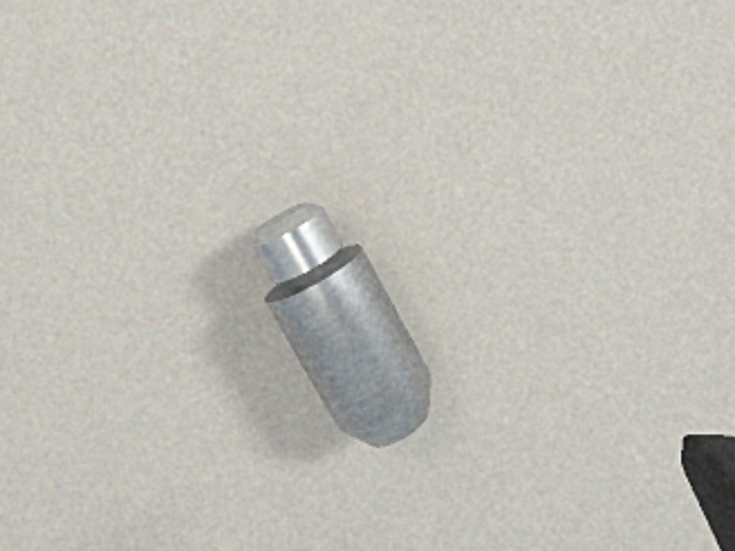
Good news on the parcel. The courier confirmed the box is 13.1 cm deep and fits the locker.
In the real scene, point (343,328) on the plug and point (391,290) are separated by 2.5 cm, point to point.
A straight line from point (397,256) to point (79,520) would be 10.2 cm long.
